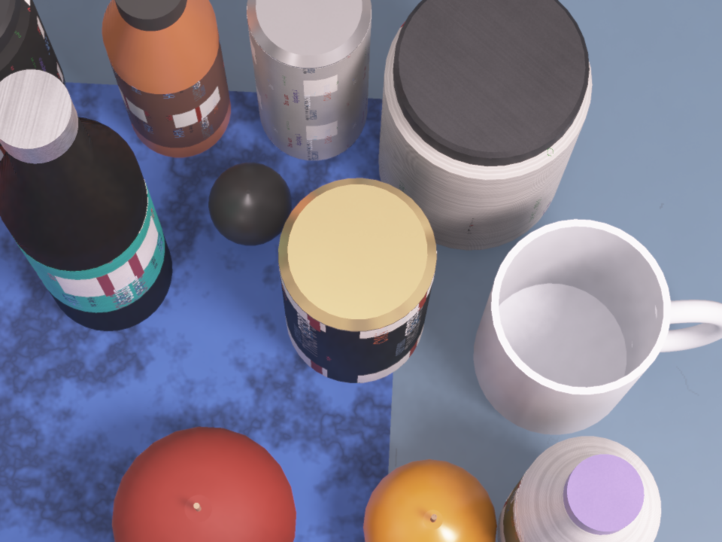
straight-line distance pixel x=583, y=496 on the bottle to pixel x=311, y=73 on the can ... 0.212 metres
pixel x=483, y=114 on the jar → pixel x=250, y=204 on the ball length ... 0.143 metres
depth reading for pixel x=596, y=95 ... 0.886 metres
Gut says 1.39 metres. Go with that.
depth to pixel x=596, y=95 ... 0.886 metres
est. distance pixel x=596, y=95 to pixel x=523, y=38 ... 0.153 metres
